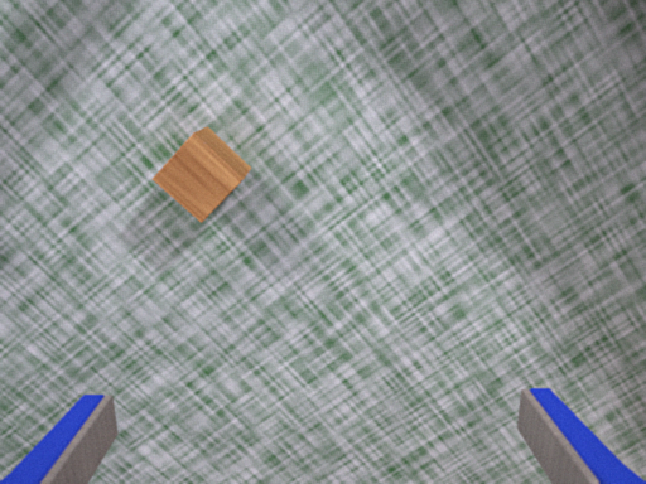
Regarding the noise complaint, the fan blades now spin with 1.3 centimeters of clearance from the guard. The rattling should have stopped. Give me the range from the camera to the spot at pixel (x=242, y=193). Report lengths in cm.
36.3

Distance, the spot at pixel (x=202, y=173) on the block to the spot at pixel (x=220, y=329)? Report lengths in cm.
14.7

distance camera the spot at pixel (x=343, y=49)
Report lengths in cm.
33.1

